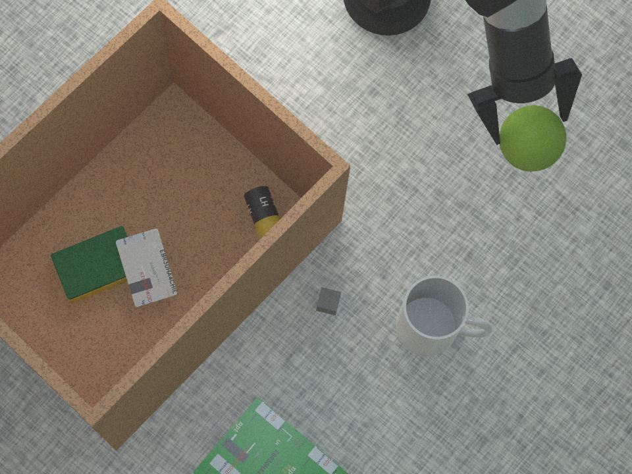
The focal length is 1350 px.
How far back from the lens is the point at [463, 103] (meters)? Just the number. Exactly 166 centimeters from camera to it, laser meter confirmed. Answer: 1.66
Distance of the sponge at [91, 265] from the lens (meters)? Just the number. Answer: 1.56
